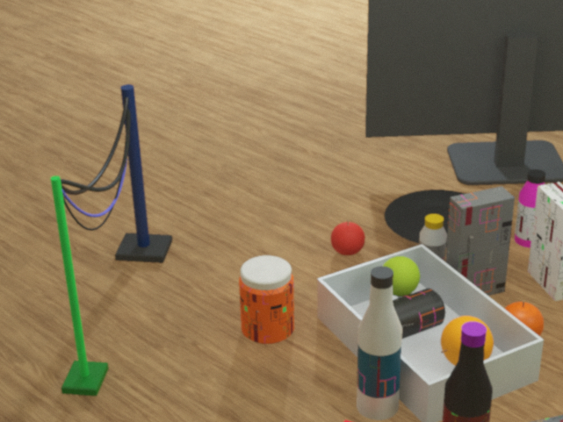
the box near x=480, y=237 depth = 1.7 m
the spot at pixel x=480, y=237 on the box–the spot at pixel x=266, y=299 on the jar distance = 0.4 m
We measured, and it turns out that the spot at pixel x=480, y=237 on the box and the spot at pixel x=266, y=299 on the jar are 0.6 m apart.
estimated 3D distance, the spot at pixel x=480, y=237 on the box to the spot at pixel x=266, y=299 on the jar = 0.6 m
